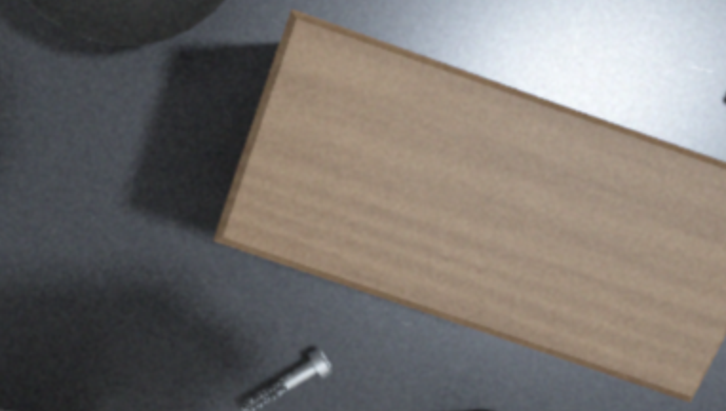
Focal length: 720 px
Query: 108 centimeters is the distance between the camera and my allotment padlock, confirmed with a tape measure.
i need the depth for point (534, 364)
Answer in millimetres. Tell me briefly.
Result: The depth is 204 millimeters.
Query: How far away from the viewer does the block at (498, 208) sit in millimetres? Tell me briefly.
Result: The depth is 133 millimeters.
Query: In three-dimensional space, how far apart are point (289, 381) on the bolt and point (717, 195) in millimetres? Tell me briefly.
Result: I'd say 106 millimeters.
